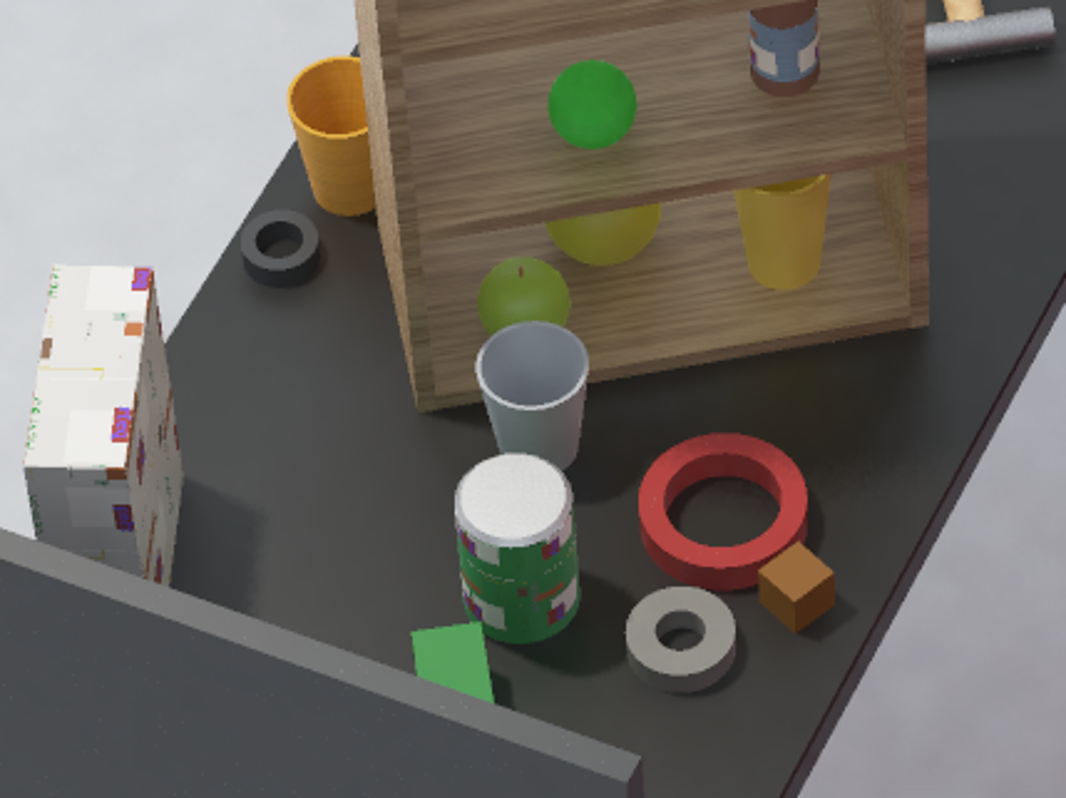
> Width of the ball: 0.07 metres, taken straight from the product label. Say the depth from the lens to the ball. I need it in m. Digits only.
5.84
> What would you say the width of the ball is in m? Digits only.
0.07
